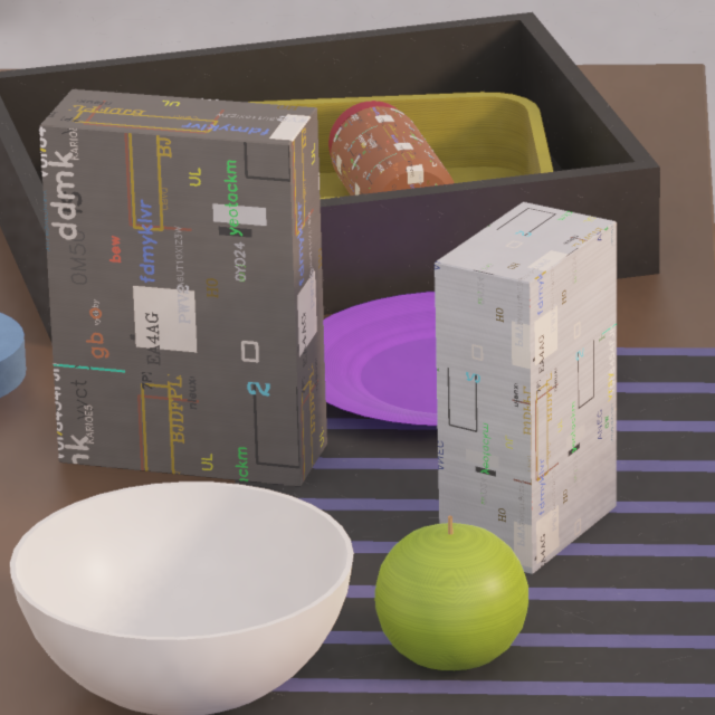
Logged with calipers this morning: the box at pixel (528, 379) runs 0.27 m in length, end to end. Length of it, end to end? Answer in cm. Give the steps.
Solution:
Real span = 27.0 cm, as given
No estimate is needed, so the answer is 27.0 cm.
